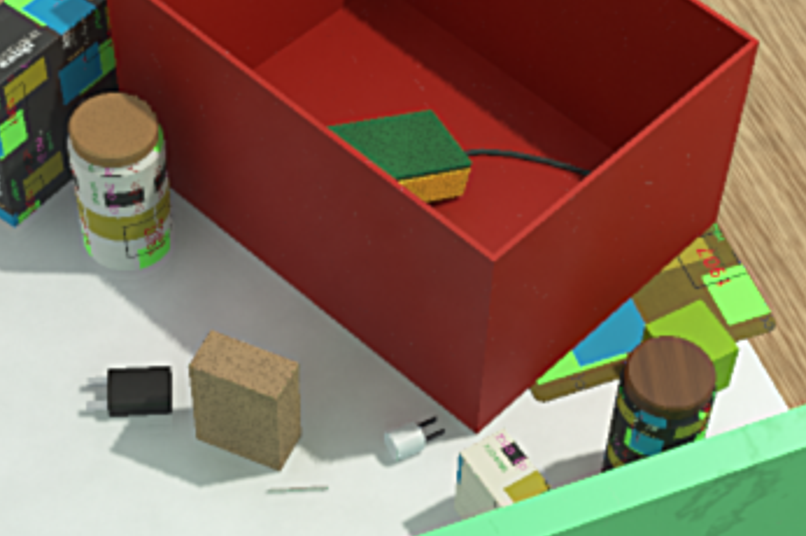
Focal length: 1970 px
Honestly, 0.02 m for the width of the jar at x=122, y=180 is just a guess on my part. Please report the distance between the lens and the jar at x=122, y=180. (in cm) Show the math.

Physical size ≈ 7.0 cm
Edge pixels: (74, 189), (166, 174)
Size in the image = √((166 - 74)² + (189 - 174)²) = 93 px
Distance = focal length × physical size / size in the image = 1970 × 7.0 / 93 = 148.3 cm
